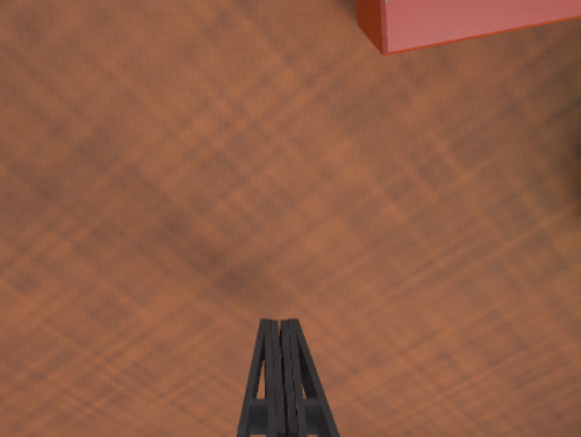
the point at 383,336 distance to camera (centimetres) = 18
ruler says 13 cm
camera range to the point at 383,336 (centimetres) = 13
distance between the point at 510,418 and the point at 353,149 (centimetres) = 10
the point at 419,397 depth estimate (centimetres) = 14
